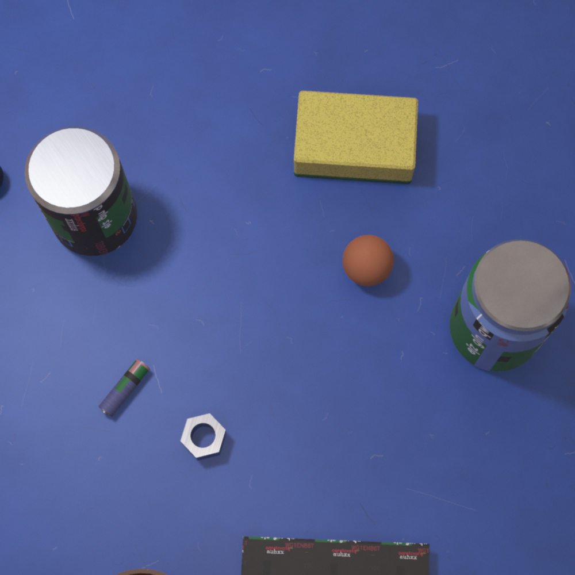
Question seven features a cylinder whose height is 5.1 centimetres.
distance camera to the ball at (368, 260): 93.7 centimetres.
